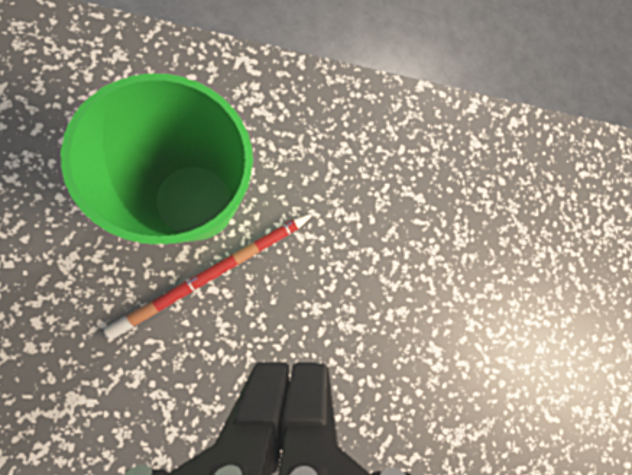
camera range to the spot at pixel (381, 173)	24.6 cm
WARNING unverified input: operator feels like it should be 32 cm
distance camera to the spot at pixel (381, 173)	24.6 cm
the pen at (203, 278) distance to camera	20.9 cm
